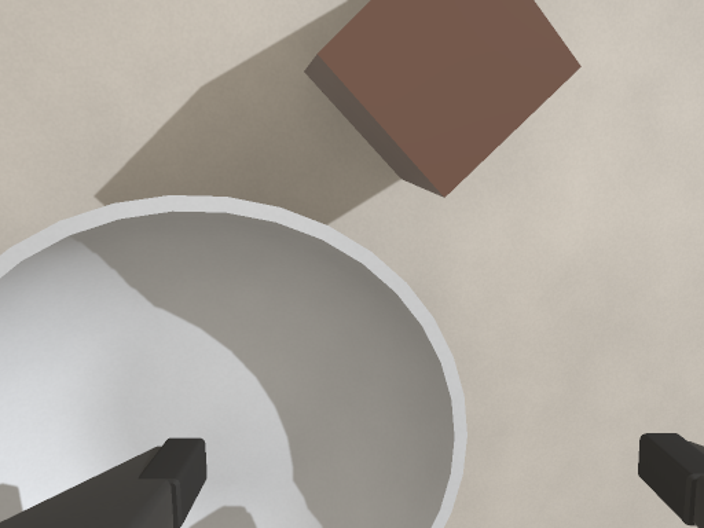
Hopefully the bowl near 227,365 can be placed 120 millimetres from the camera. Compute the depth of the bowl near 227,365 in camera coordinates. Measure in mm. around 137 mm
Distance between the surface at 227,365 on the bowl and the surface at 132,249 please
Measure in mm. around 39 mm
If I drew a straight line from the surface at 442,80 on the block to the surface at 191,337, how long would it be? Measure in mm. around 84 mm
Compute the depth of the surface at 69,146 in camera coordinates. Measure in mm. around 122 mm
